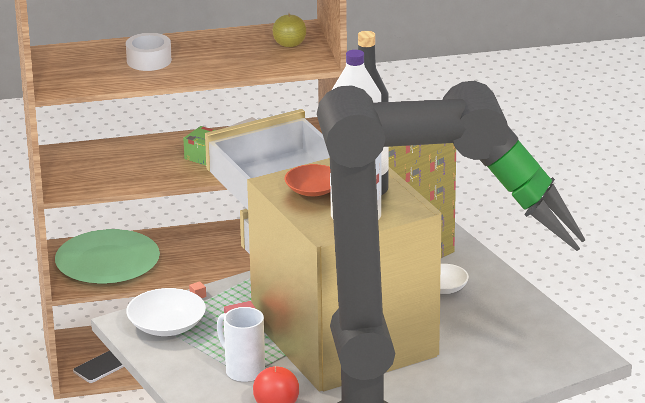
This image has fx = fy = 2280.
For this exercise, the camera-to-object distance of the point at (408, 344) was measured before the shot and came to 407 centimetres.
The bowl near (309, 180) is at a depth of 407 centimetres.
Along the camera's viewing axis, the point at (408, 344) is 407 centimetres out.
